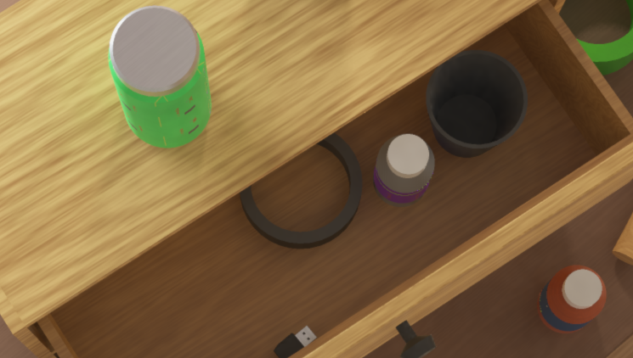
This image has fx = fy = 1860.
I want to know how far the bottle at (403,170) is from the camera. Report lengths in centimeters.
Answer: approx. 134.7 cm
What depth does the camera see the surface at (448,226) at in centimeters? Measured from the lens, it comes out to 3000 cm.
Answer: I think there's been a mix-up: it looks like 142.9 cm, not 3000 cm.
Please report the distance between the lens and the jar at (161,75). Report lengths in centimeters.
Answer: approx. 114.4 cm
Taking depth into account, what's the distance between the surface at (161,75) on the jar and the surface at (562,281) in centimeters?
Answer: approx. 48.8 cm
